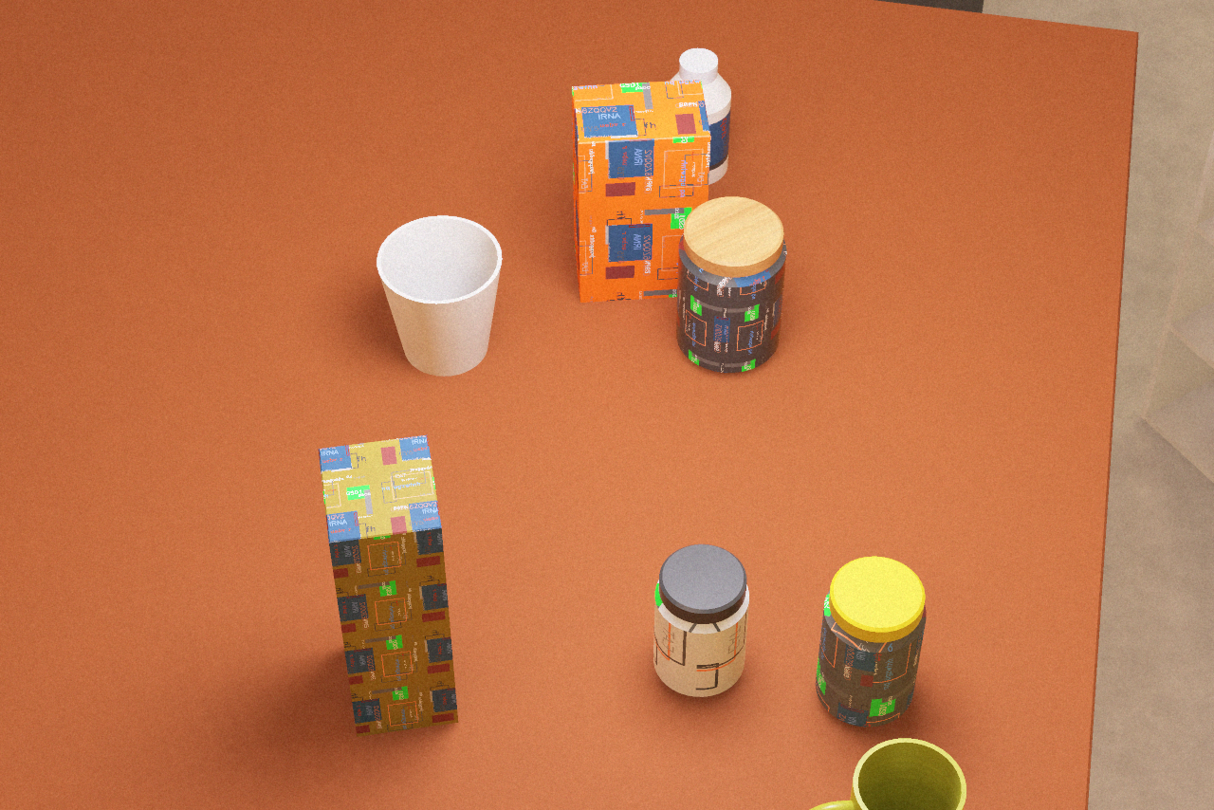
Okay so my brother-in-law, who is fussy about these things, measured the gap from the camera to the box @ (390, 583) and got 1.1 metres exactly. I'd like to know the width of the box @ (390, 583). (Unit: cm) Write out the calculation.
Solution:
Distance = 110.0 cm (from the question)
Opposite edges: (336, 592), (445, 579)
Apparent size = sqrt((445 - 336)^2 + (592 - 579)^2) = 110 px
Focal length: about 2320 px
Physical size = distance * apparent size / focal length = 110.0 * 110 / 2320 = 5.2 cm
